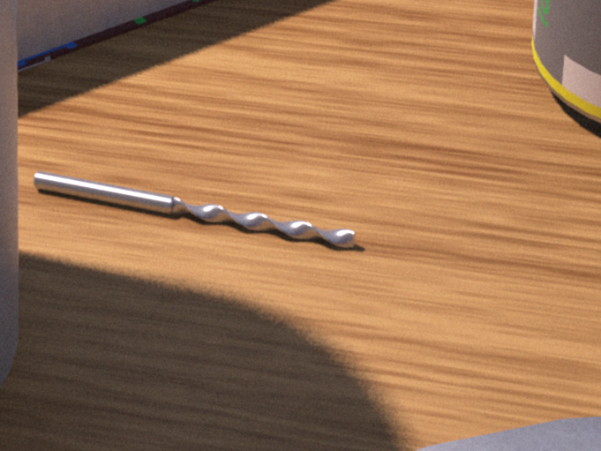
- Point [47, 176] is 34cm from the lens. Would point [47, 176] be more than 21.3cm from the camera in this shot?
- Yes
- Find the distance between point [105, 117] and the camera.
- The camera is 36.2cm from point [105, 117].
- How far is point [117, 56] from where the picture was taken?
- 38.1cm from the camera.
